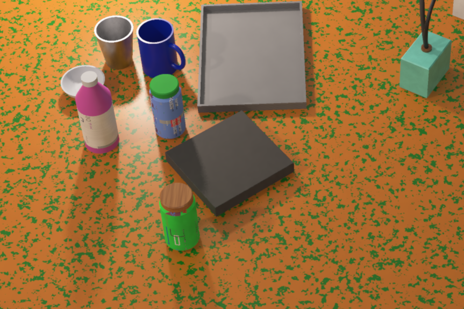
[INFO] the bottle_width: 7 centimeters
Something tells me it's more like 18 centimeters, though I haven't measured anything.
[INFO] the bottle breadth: 7 centimeters
